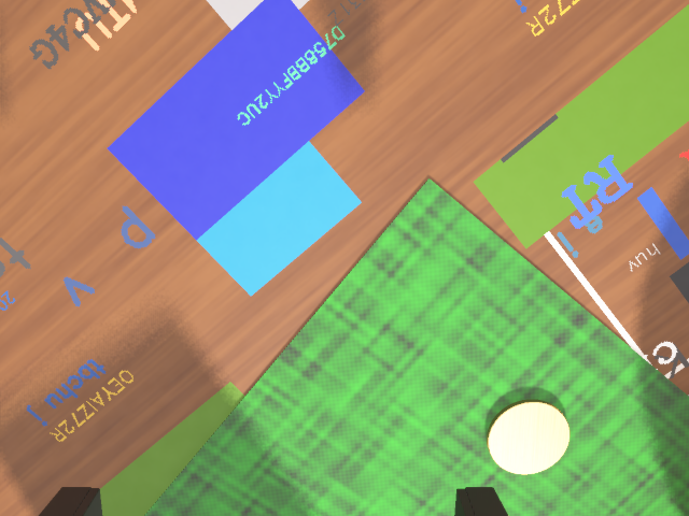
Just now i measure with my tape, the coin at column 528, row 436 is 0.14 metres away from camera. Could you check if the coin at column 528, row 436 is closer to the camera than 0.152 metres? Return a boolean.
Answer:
true
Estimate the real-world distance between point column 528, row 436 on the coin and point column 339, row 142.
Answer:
0.085 metres
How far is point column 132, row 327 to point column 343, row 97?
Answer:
It comes to 0.07 metres.
